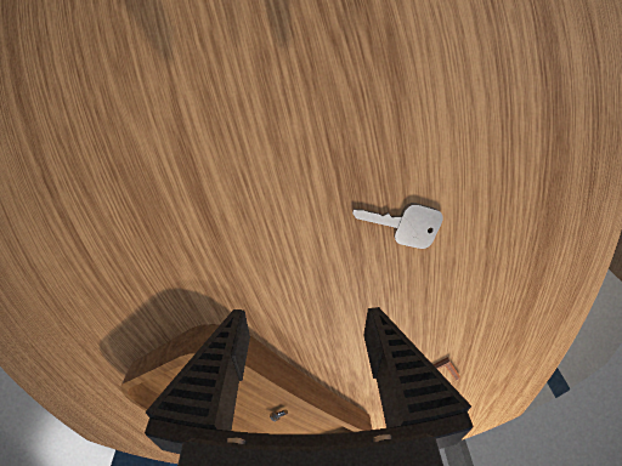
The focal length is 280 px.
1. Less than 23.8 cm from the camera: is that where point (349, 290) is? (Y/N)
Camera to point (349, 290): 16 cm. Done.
Y
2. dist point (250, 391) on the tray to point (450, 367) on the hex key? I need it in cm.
17.2 cm
